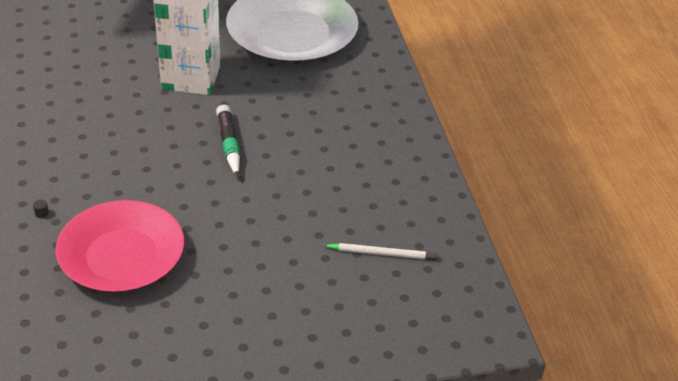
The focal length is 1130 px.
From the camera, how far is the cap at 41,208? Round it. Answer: 4 feet
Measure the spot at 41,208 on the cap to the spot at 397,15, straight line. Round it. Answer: 5 feet
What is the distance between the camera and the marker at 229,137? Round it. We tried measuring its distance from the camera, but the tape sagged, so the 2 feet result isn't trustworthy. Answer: 5 feet
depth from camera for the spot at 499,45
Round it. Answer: 9 feet
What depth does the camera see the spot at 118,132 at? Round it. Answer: 5 feet
